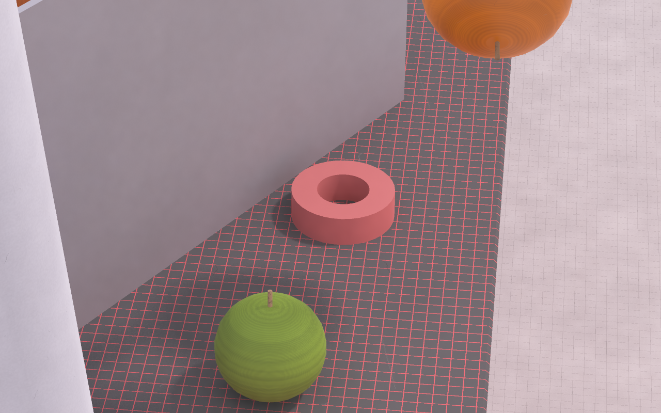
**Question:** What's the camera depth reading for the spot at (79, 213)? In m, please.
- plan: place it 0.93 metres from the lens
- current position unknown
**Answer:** 1.27

